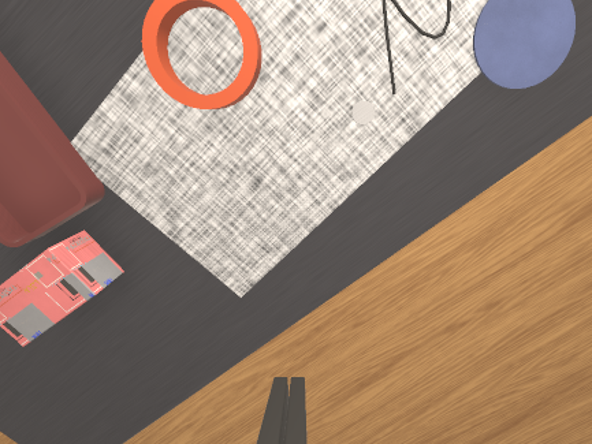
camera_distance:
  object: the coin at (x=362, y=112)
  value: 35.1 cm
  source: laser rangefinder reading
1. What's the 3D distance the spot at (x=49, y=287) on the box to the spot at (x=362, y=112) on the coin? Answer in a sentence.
The straight-line distance between the spot at (x=49, y=287) on the box and the spot at (x=362, y=112) on the coin is 35.5 cm.
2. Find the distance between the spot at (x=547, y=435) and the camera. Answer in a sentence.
Seen from the camera, the spot at (x=547, y=435) lies at a depth of 160.9 cm.
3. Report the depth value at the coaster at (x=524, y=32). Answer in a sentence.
The distance from the camera to the coaster at (x=524, y=32) is 31.7 cm.
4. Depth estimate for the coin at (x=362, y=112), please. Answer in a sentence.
The scene depth at the coin at (x=362, y=112) is 35.1 cm.
